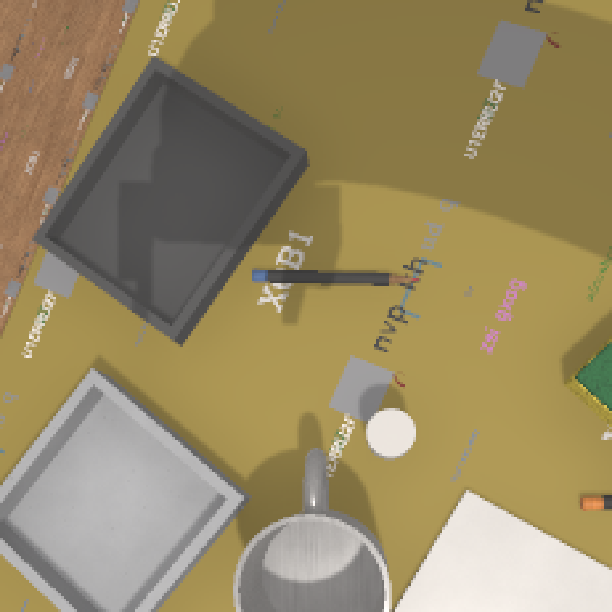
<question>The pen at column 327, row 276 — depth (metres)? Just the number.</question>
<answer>0.503</answer>
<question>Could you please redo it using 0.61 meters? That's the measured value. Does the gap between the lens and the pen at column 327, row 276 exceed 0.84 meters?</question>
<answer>Nope.</answer>
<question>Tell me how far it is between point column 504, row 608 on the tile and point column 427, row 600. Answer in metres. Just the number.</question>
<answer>0.053</answer>
